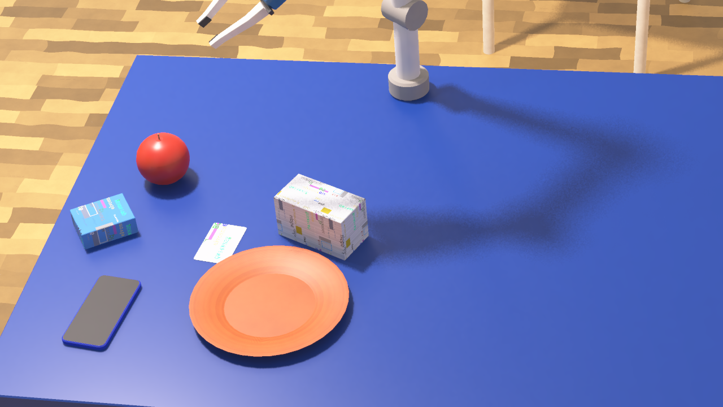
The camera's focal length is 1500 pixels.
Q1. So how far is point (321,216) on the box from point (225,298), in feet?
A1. Approx. 0.6 feet.

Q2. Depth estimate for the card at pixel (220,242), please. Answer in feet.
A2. Approx. 7.4 feet.

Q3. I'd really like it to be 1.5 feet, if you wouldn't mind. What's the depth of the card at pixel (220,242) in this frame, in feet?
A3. Approx. 7.4 feet.

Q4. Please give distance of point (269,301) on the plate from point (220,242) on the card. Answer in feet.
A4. Approx. 0.5 feet.

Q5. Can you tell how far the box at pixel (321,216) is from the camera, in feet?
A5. Approx. 7.2 feet.

